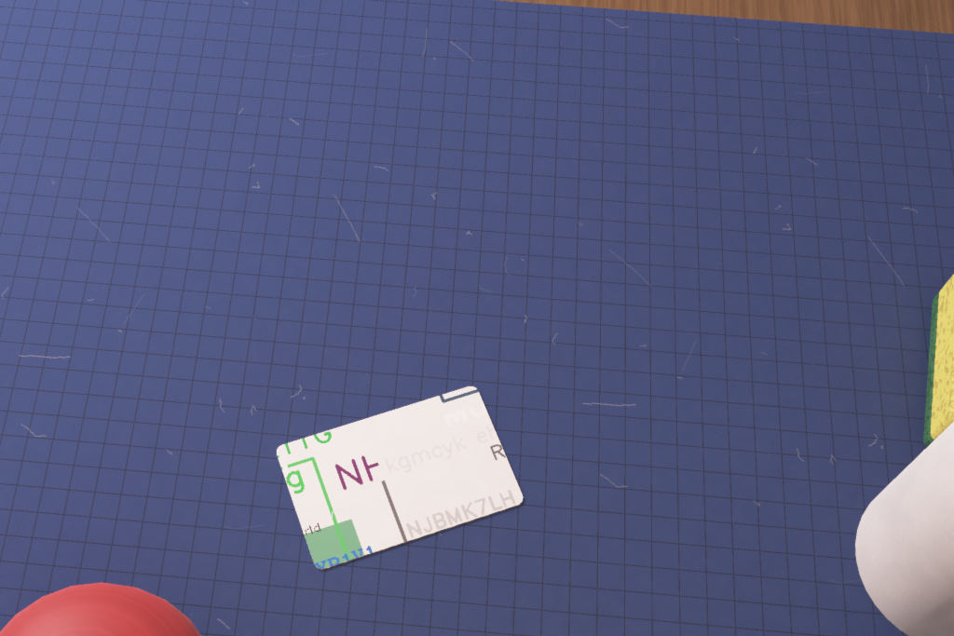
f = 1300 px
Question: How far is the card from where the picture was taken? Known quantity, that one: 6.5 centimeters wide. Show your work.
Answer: True size = 6.5 cm (given)
Endpoints: (379, 414), (420, 536)
Size in pixels = sqrt((420 - 379)**2 + (536 - 414)**2) = 129 px
Distance = focal length * true size / size in pixels = 1300 * 6.5 / 129 = 65.5 cm
